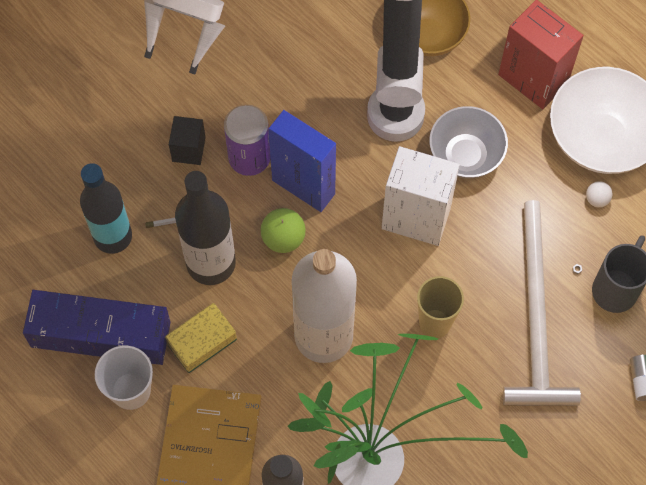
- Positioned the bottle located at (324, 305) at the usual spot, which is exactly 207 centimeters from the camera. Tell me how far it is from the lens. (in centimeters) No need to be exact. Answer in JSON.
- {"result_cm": 207}
